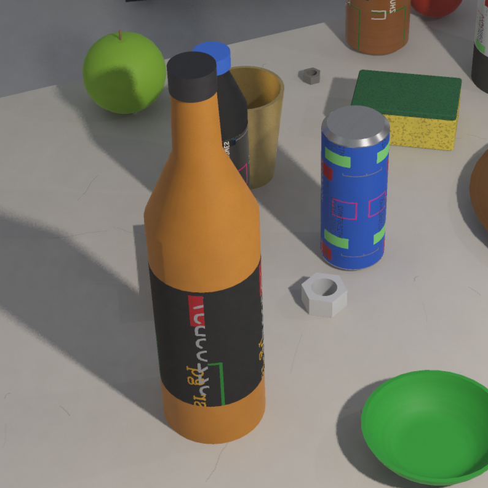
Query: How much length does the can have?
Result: 13.9 centimeters
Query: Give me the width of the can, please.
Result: 5.2 centimeters
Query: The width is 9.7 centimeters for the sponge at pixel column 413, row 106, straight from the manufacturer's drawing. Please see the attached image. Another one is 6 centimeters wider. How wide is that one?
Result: 15.7 centimeters
